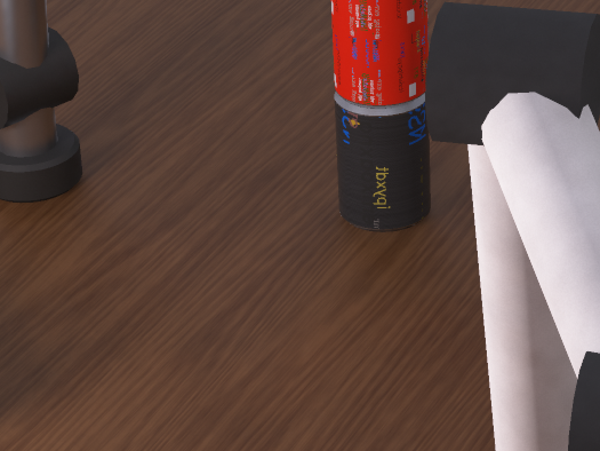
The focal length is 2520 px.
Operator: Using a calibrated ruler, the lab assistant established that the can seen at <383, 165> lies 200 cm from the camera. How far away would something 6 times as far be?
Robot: That would be 1200 cm.
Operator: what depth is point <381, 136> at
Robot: The depth is 198.7 cm.
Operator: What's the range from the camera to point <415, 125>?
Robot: It's 199.4 cm away.
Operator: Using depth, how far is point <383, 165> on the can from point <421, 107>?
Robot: I get 5.5 cm.
